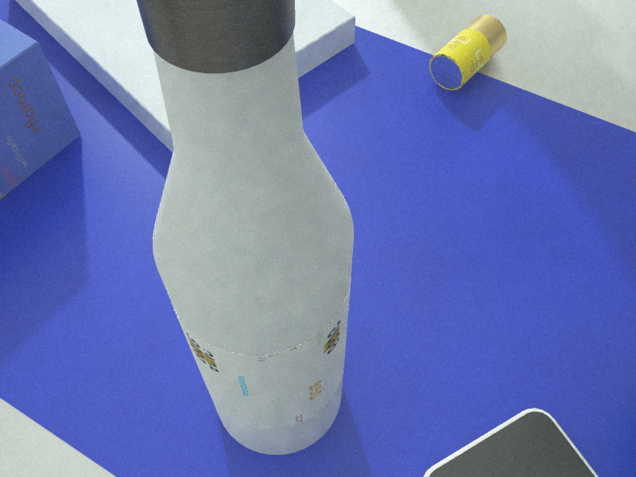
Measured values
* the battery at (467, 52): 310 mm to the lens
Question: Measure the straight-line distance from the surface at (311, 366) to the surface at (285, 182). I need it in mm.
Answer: 65

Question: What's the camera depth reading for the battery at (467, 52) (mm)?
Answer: 310

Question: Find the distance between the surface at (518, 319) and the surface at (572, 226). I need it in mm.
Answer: 53

